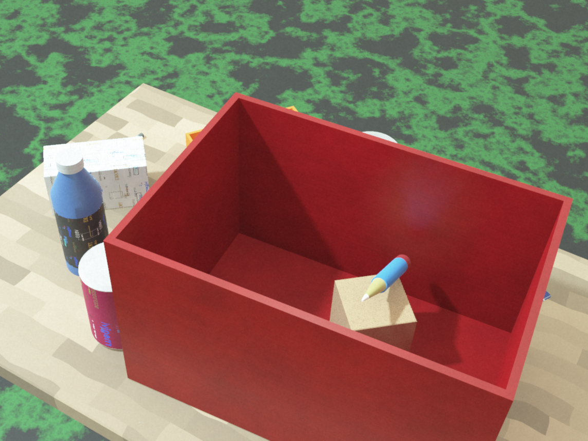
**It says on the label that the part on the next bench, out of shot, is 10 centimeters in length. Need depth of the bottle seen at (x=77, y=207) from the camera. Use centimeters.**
88.9 cm

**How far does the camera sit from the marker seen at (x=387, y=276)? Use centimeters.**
84.5 cm

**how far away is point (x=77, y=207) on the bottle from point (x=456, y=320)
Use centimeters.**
46.3 cm

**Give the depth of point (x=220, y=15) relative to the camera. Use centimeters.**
271.8 cm

